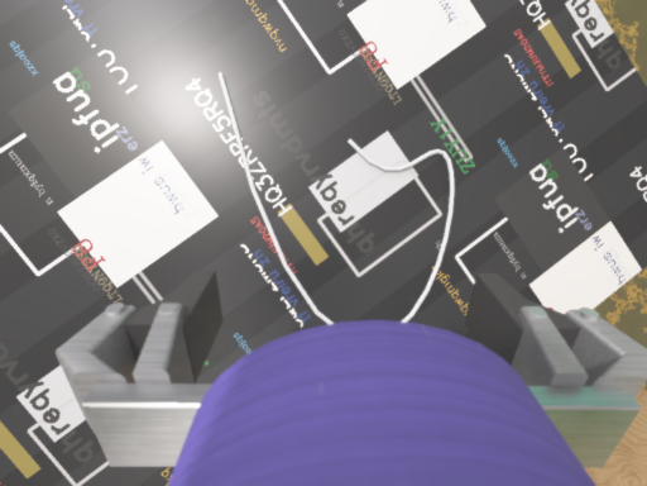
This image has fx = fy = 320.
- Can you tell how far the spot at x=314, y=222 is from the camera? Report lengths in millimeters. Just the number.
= 226
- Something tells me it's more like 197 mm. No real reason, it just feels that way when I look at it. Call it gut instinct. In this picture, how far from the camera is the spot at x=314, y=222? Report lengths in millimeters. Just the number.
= 226
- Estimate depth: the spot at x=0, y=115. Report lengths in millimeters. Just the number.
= 206
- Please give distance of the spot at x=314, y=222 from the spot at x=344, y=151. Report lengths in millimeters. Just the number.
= 54
